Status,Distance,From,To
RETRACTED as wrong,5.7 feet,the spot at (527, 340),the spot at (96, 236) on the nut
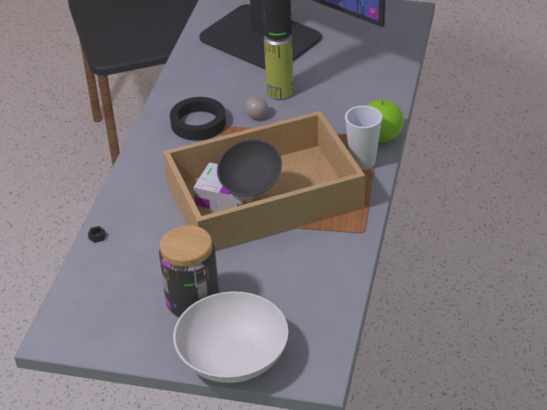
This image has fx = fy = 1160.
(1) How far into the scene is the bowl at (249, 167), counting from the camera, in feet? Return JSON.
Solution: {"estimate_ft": 6.6}
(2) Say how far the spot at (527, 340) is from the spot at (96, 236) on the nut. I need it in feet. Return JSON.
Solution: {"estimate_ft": 4.6}
